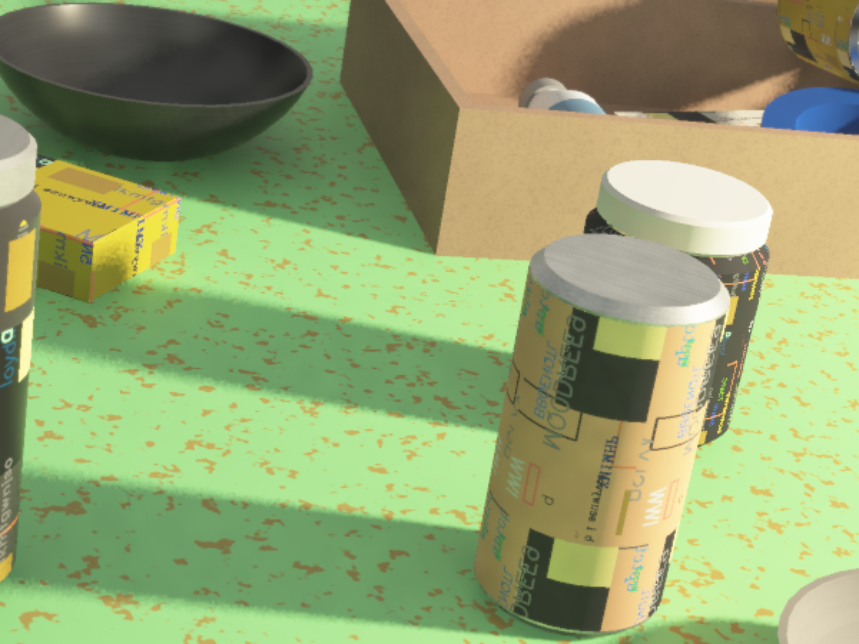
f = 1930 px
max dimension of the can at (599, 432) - 133 mm
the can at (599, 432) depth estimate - 609 mm
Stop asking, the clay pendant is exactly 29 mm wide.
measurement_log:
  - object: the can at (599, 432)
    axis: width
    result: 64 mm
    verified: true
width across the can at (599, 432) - 64 mm
